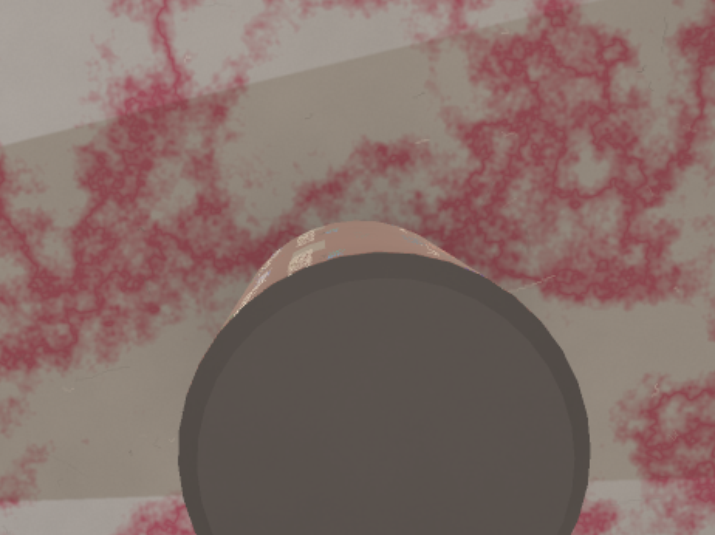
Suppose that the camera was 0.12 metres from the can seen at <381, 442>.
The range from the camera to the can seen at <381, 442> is 0.12 metres.
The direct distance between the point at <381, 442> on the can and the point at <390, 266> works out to 0.024 metres.
